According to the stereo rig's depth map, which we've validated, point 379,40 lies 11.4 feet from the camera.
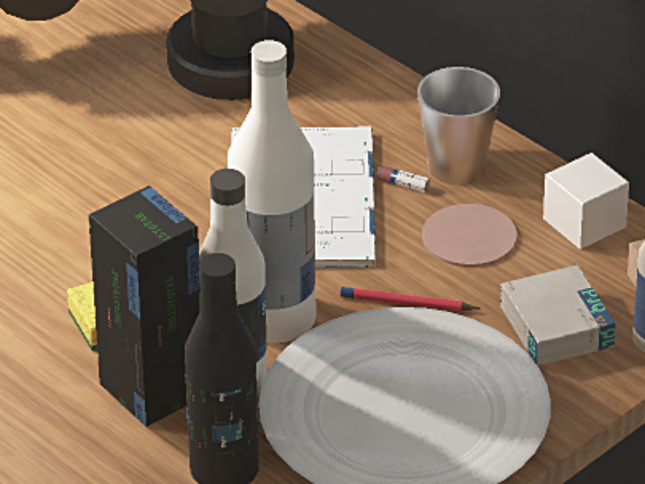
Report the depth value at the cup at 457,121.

9.5 feet

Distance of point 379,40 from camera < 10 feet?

no

